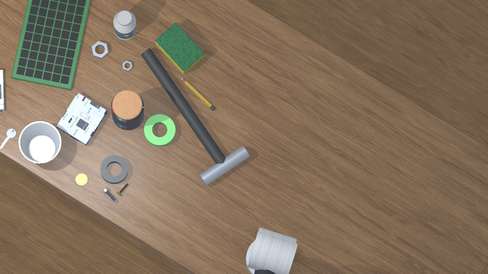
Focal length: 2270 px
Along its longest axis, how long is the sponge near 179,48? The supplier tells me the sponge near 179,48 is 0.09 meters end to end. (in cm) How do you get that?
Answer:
Physical size ≈ 9.0 cm (from the question)
No estimate is needed, so the answer is 9.0 cm.
